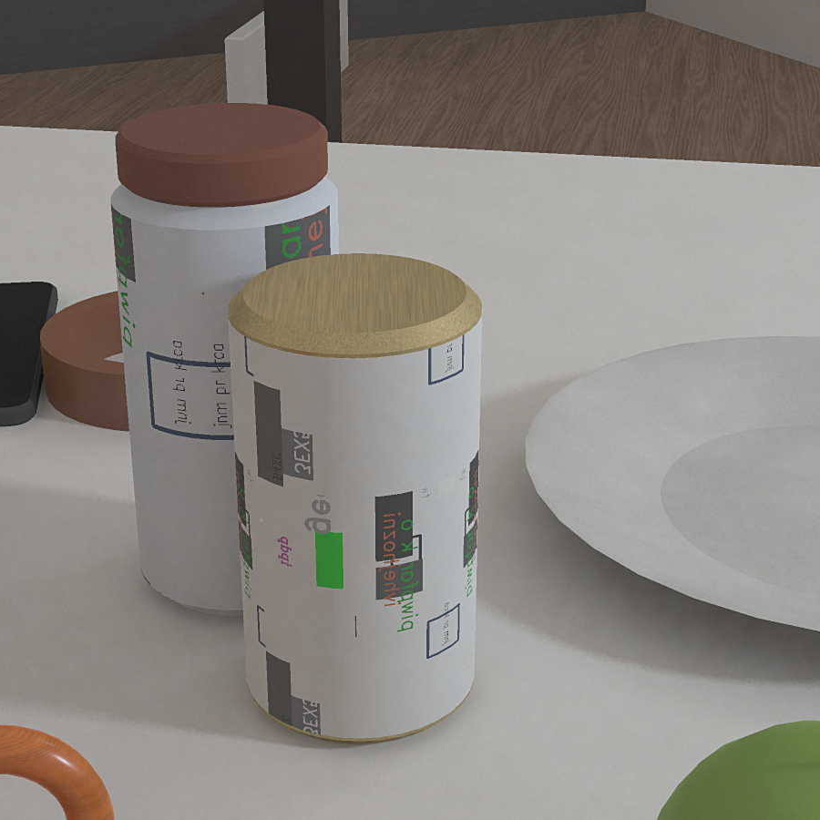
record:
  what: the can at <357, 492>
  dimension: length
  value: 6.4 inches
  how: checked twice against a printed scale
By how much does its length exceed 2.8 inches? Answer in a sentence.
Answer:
Going by the figure you gave, it's 3.6 inches.
